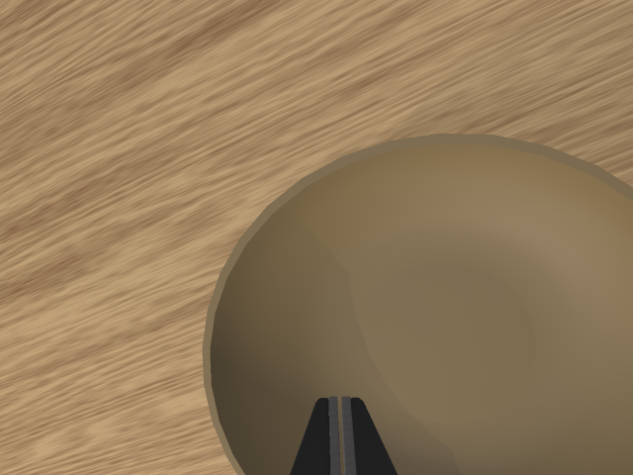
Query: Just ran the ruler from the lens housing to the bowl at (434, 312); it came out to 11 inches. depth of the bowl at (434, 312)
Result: It's 11 inches away.
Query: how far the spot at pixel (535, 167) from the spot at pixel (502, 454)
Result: It comes to 6.3 inches.
